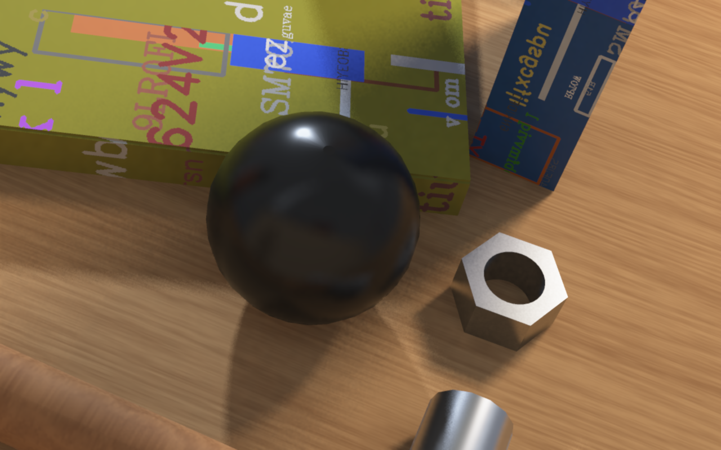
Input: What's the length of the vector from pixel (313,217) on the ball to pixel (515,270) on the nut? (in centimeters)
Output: approximately 9.6 cm
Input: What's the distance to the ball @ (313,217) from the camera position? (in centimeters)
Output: approximately 33.4 cm
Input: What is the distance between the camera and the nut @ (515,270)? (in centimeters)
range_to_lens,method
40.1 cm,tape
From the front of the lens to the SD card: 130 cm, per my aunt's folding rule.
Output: 40.1 cm
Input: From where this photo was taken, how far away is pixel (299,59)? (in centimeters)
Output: approximately 42.6 cm
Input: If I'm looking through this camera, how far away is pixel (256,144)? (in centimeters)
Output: approximately 34.8 cm
